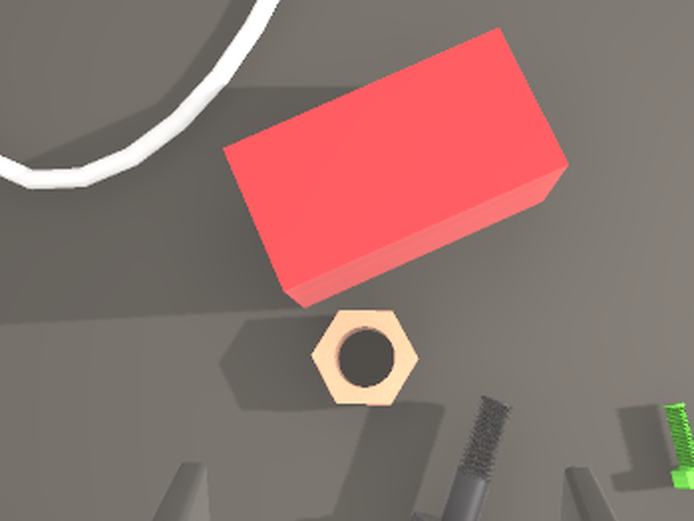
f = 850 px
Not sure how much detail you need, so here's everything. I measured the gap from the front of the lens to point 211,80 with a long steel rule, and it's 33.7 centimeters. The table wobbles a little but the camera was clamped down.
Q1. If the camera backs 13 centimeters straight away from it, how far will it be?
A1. 46.7 centimeters

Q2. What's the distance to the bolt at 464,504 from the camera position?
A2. 29.2 centimeters

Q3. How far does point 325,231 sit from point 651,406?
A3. 14 centimeters

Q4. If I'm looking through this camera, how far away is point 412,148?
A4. 27.8 centimeters

